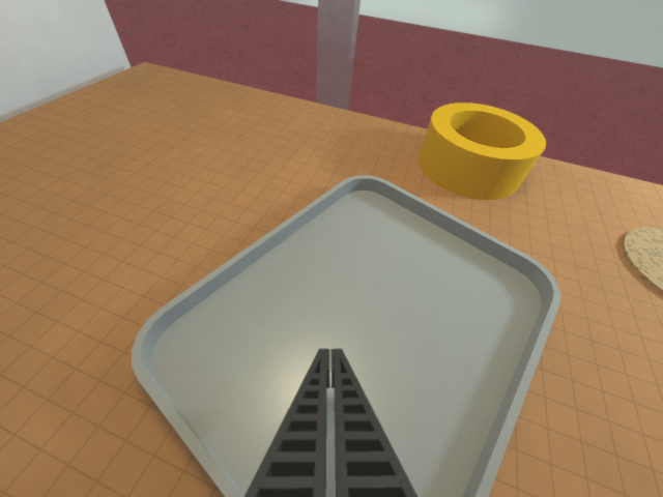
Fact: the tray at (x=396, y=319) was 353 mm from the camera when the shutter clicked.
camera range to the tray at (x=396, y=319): 353 mm
